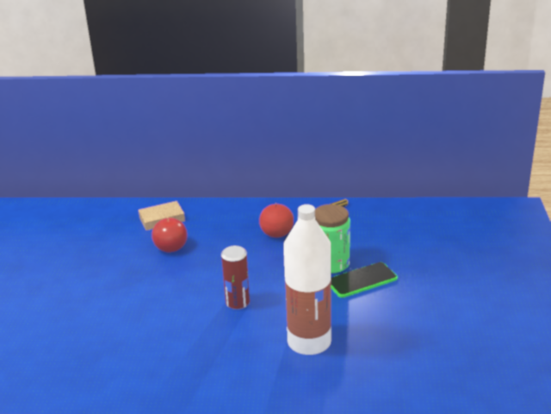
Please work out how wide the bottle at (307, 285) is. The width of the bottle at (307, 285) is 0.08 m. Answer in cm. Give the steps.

Physical size ≈ 8.0 cm, as given
So the width is 8.0 cm.
